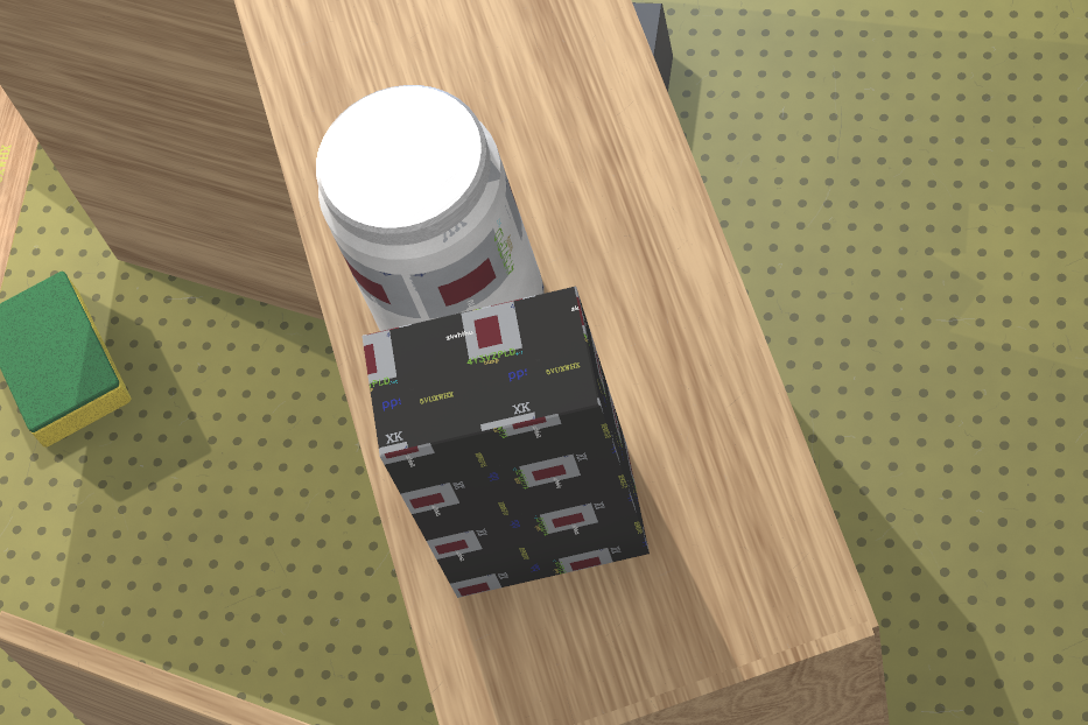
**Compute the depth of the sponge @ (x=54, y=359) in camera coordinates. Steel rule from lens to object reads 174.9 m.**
I think there's been a mix-up: it looks like 174.9 centimetres, not 174.9 m.

